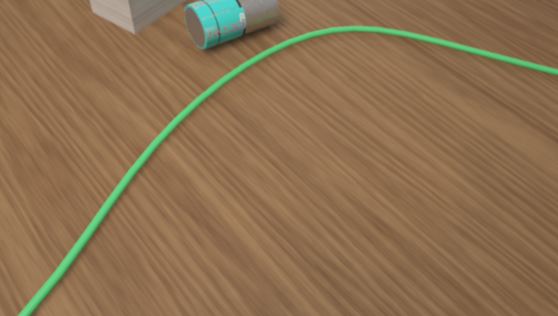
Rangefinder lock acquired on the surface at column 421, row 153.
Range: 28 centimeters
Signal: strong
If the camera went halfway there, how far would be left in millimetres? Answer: 140 mm.
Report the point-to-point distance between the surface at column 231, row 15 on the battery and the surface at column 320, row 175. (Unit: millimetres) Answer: About 124 mm.
